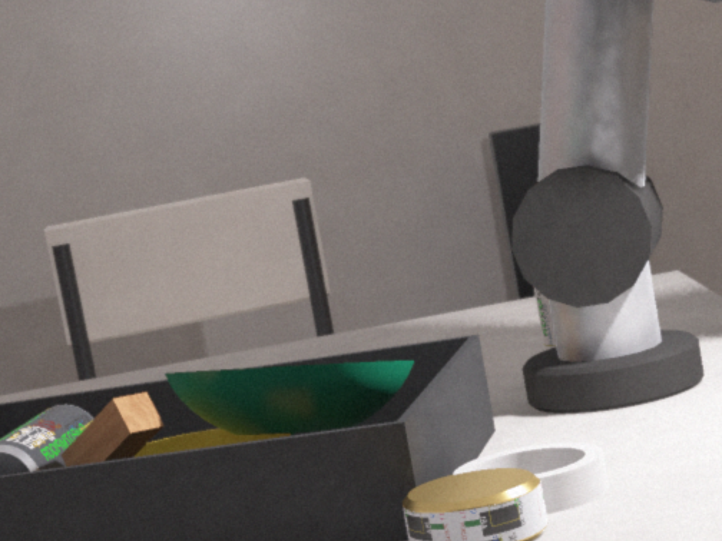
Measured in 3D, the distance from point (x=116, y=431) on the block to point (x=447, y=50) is 3.26 m.
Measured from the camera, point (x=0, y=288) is 4.55 m away.
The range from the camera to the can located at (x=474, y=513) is 1.29 m.
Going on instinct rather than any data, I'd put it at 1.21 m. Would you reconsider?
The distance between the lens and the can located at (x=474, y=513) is 1.29 m.
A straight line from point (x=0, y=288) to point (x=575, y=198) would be 3.05 m long.
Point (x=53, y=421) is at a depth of 1.54 m.
